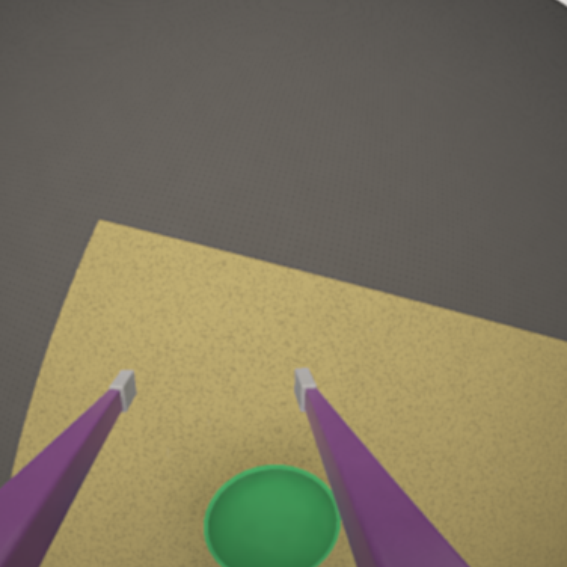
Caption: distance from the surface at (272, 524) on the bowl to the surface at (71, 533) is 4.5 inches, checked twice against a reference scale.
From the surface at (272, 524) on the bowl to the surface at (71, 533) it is 4.5 inches.
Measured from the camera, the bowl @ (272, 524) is 6.4 inches away.
